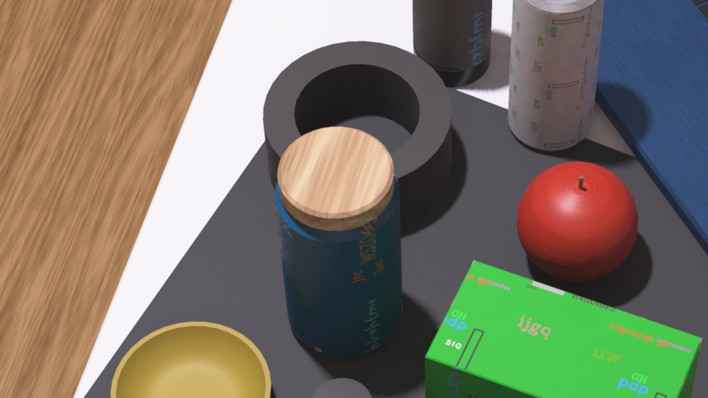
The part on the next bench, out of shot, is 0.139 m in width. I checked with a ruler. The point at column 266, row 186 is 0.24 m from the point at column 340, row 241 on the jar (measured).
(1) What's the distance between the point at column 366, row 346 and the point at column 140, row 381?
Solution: ~0.171 m
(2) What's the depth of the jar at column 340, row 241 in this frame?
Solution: ~1.367 m
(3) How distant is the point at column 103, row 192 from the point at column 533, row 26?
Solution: ~1.405 m
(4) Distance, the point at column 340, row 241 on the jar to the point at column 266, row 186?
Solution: 0.24 m
